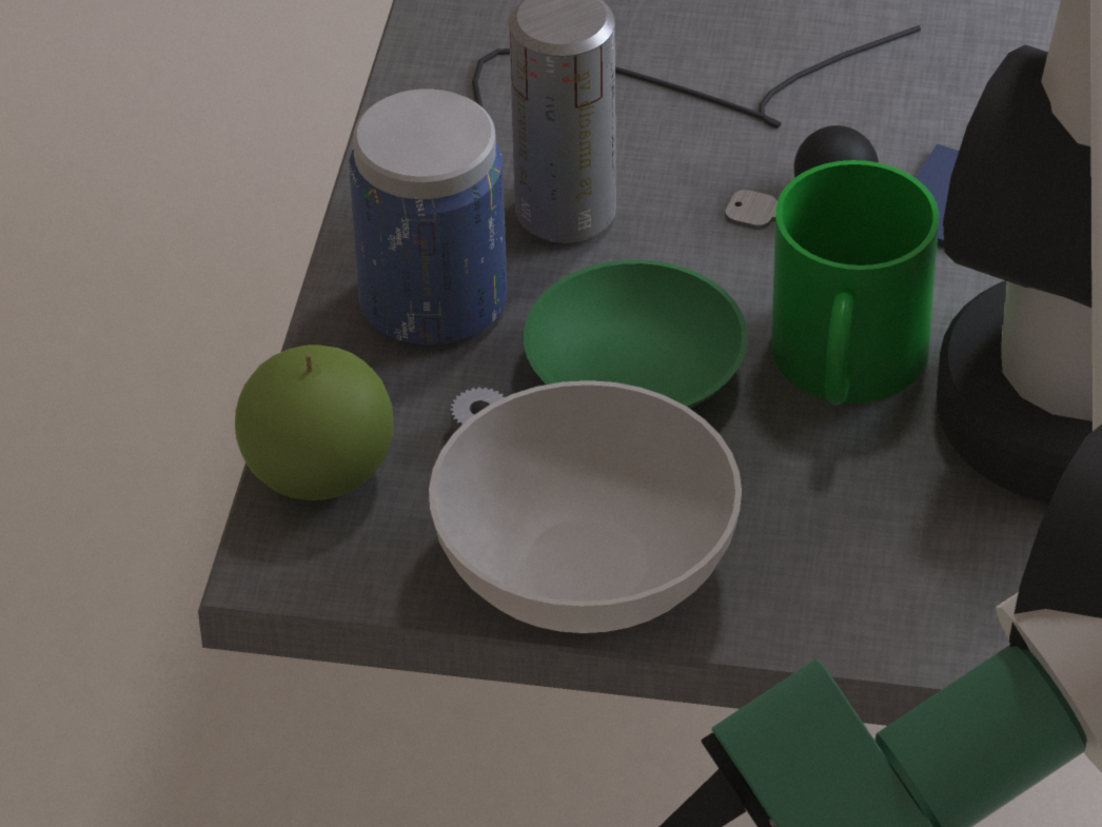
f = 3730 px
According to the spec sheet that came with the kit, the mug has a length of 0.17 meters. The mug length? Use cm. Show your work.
Physical size = 17.0 cm, as given
No estimate is needed, so the answer is 17.0 cm.
